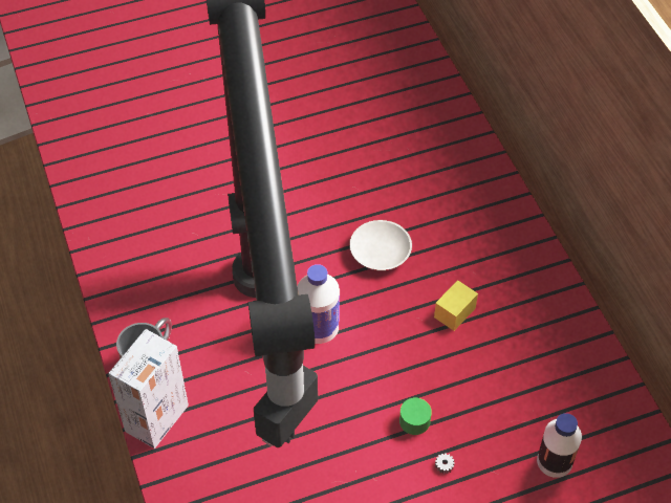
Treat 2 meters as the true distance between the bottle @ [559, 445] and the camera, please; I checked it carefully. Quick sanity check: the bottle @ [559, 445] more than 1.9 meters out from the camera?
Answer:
Yes.
